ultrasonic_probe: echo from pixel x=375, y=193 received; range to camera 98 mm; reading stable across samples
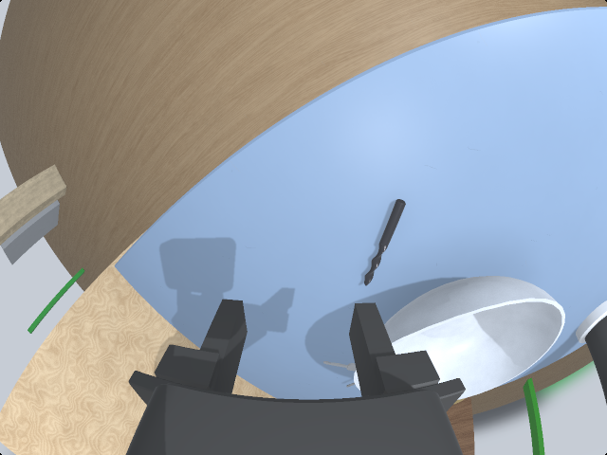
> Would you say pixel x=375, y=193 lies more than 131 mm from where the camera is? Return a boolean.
False
